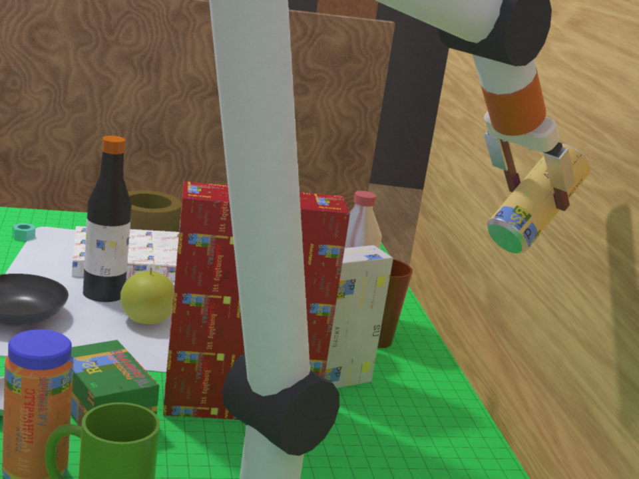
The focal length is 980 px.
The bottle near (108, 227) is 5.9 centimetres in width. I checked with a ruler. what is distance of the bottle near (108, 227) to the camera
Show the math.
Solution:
Real span = 5.9 cm (your figure)
Edge pixels: (86, 217), (130, 220)
Apparent span = sqrt((130 - 86)^2 + (220 - 217)^2) = 44 px
Depth = focal length * real span / apparent span = 980 * 5.9 / 44 = 131.4 cm
